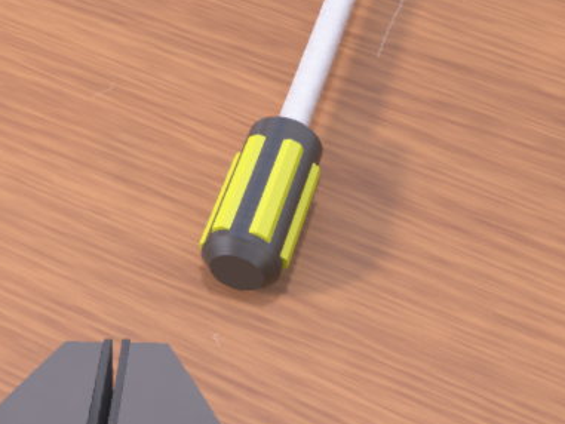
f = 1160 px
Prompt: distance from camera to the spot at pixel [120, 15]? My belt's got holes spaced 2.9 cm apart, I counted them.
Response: About 32.4 cm.

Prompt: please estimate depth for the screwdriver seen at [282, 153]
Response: About 26.9 cm.

